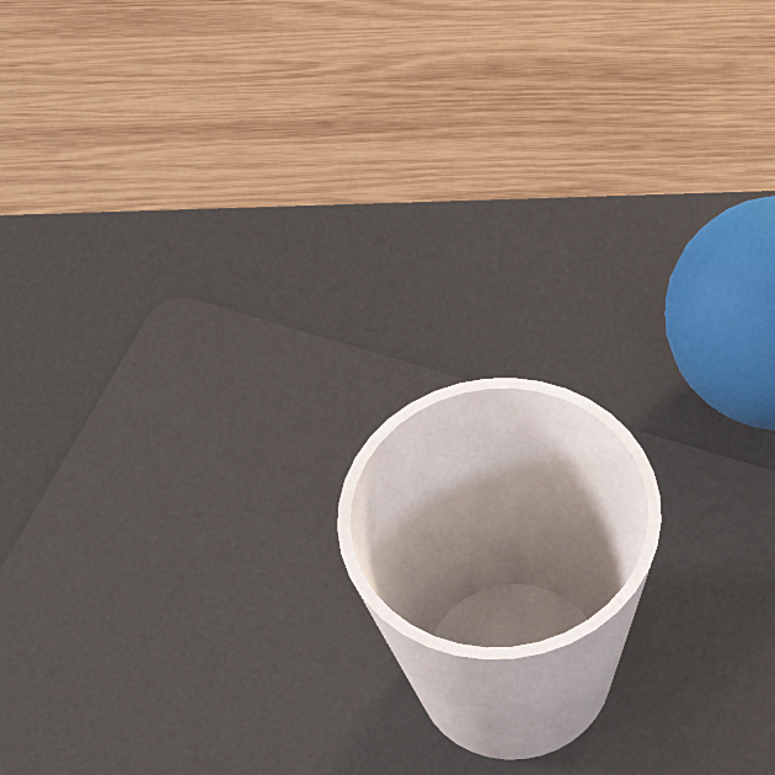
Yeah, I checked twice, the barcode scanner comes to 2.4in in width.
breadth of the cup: 2.9in
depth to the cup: 21.1in
